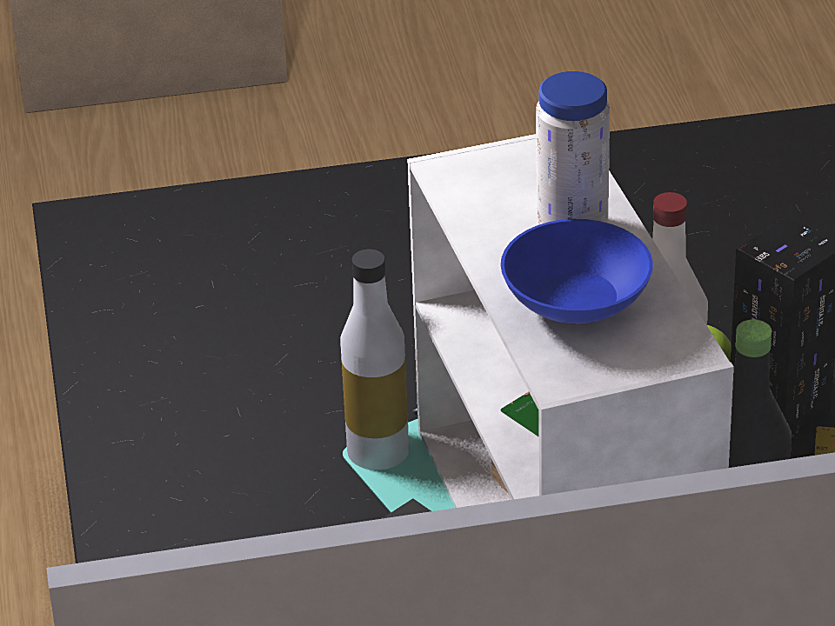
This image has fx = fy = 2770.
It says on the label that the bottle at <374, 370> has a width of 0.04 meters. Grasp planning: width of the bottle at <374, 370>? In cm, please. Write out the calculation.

Actual span ≈ 4.0 cm (from the question)
There's nothing to calculate: the width is 4.0 cm.
